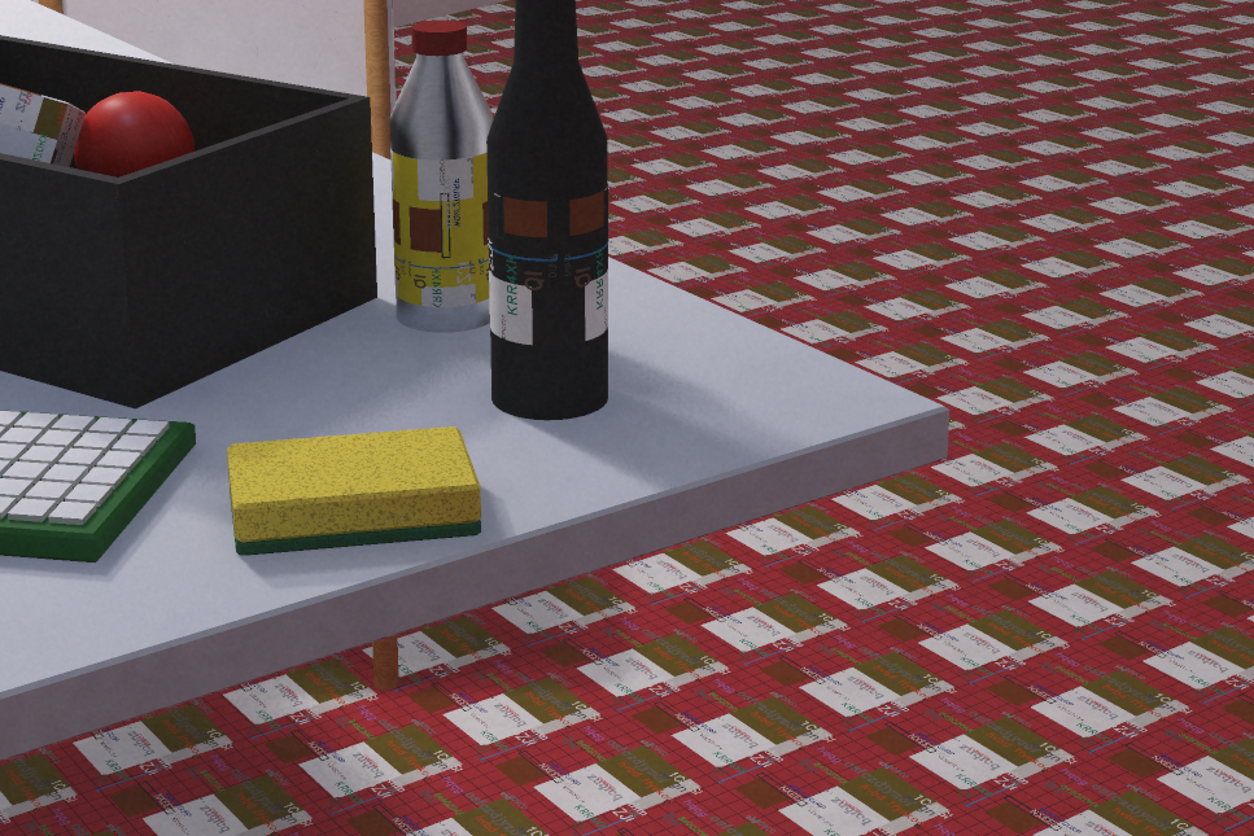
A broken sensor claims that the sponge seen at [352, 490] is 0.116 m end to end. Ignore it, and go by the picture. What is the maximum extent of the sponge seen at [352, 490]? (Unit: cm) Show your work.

Depth ≈ 99.2 cm
Opposite edges: (231, 500), (476, 479)
Size in pixels = √((476 − 231)² + (500 − 479)²) = 246 px
Focal length ≈ 2250 px
Physical size = depth × size in pixels ÷ focal length = 99.2 × 246 ÷ 2250 = 10.8 cm
